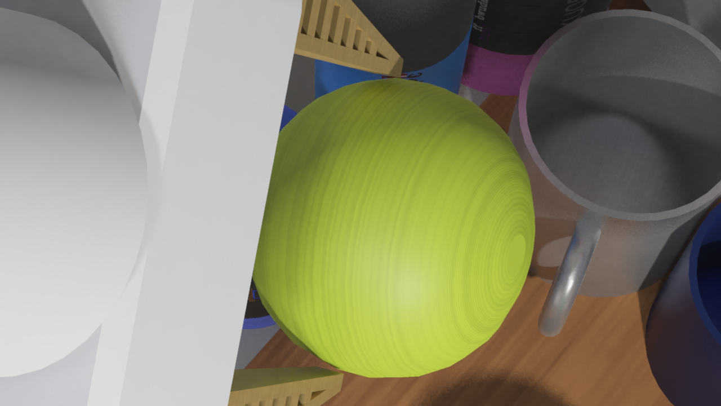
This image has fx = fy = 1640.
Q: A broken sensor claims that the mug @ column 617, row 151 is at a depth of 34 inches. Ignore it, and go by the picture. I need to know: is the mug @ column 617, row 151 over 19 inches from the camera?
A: yes
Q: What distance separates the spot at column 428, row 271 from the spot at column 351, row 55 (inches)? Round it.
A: The distance is about 2 inches.
